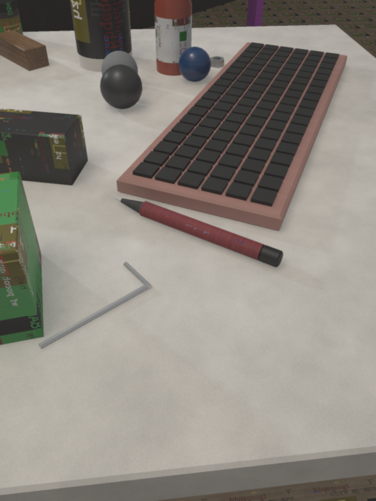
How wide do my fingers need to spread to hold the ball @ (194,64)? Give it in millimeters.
approximately 36 mm
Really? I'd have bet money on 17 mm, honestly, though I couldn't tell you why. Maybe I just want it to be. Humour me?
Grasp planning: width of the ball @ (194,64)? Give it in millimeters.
approximately 36 mm
